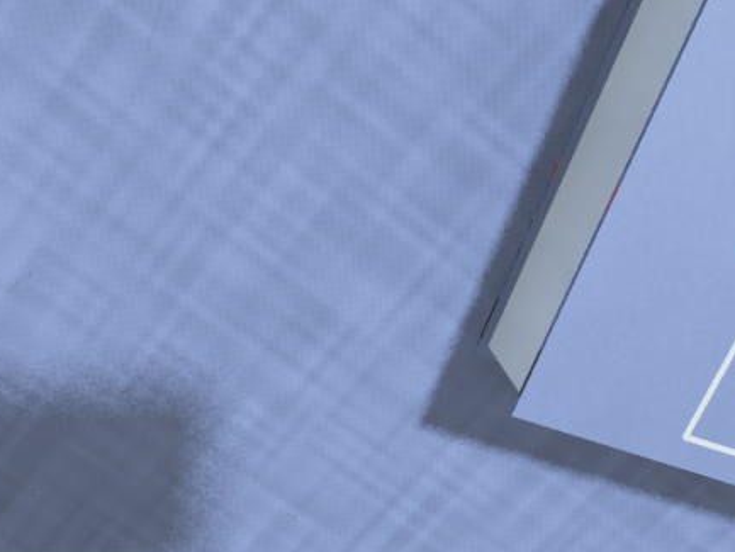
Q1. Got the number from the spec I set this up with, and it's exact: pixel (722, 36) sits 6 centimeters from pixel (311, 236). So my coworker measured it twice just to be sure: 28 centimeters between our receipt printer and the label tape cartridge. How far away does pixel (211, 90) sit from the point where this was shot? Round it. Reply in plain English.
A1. The camera is separated from pixel (211, 90) by 12 centimeters.

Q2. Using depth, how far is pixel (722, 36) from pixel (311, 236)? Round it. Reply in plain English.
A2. Going straight from pixel (722, 36) to pixel (311, 236) covers 6 centimeters.

